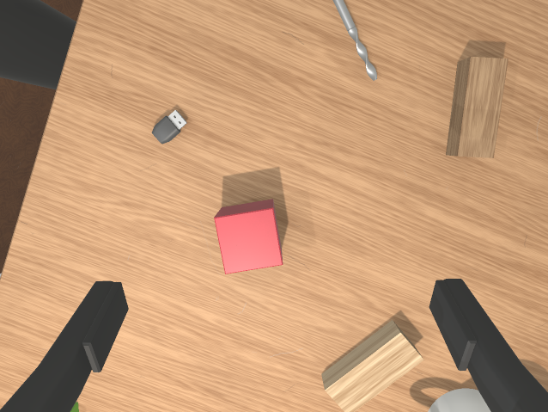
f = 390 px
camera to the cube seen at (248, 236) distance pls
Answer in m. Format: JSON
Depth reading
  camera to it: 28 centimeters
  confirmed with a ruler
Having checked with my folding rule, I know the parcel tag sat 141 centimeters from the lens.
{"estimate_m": 0.28}

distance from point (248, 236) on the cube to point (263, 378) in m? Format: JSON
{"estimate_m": 0.147}

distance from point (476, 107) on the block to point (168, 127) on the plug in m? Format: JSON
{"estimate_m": 0.23}

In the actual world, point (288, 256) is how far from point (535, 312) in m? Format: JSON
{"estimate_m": 0.219}

